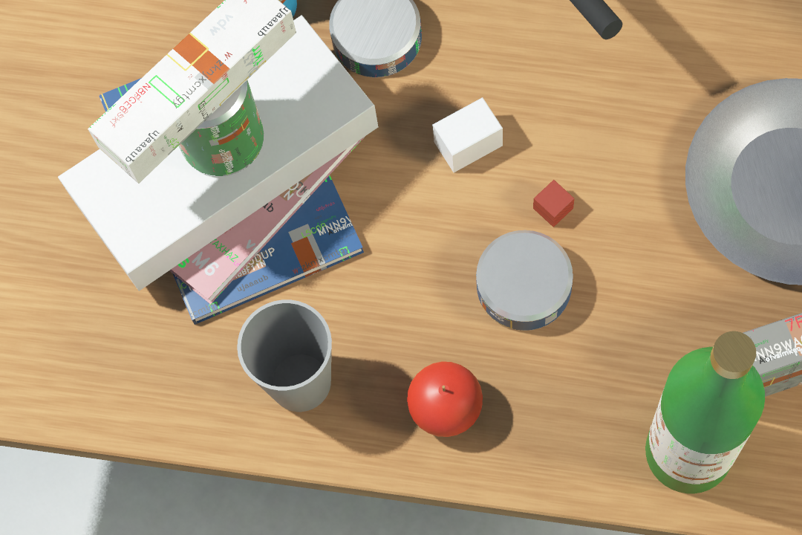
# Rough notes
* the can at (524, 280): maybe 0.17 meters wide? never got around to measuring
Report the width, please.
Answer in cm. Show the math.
Distance from the camera ~ 147.1 cm
Opposite edges: (477, 280), (572, 280)
Apparent size = 572 - 477 = 95 px
Focal length ~ 1680 px
Physical size = distance from the camera * apparent size / focal length = 147.1 * 95 / 1680 = 8.3 cm
